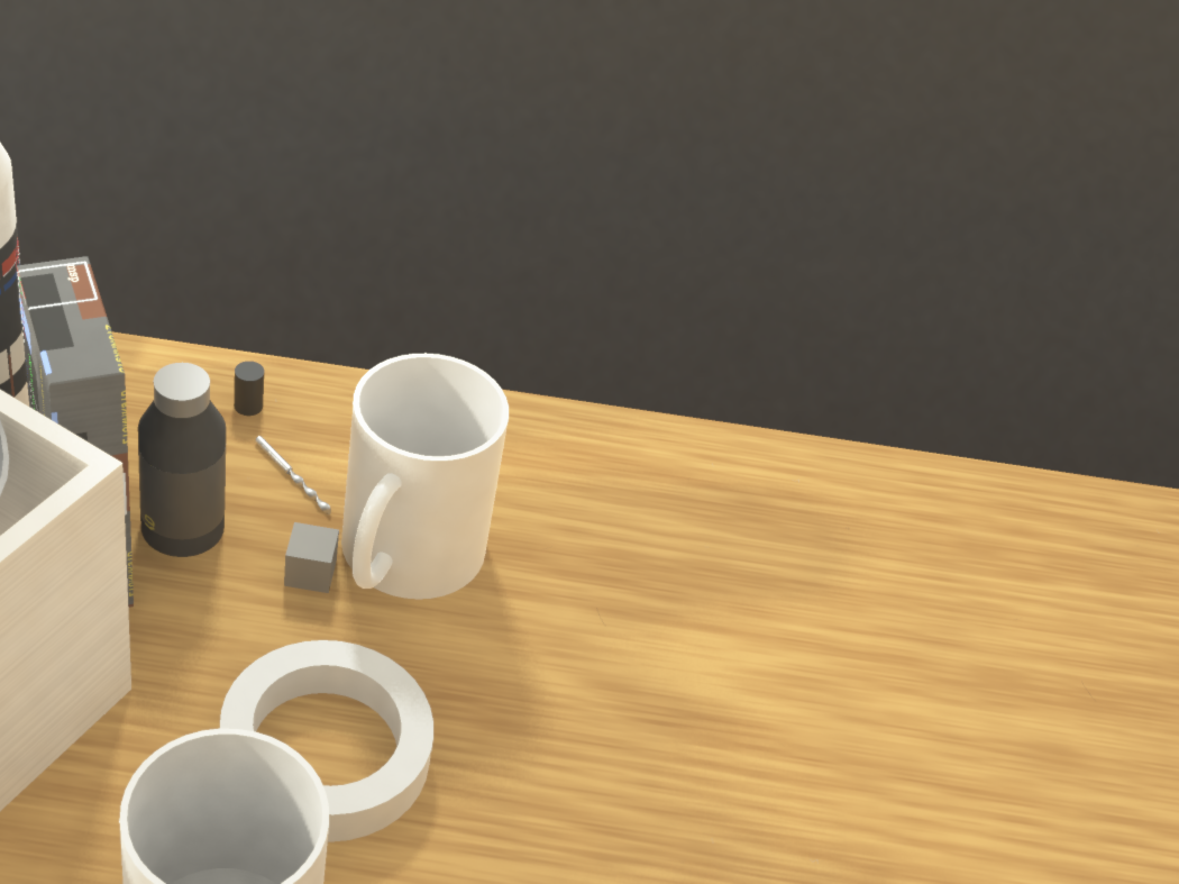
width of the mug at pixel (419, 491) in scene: 0.082 m.
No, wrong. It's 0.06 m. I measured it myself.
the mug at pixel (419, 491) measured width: 0.06 m.
